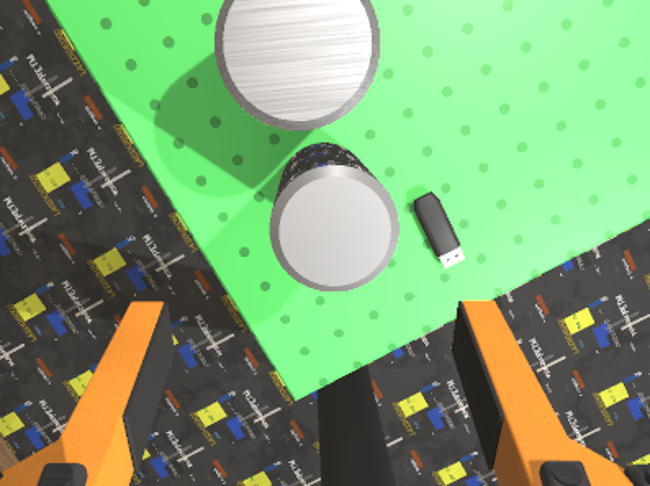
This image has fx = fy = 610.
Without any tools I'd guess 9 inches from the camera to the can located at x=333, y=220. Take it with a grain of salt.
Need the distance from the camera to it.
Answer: About 9.6 inches
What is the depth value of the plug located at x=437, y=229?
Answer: About 14.8 inches
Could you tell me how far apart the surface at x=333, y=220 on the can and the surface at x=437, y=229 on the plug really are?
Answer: About 5.8 inches
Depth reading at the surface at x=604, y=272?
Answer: About 50.9 inches
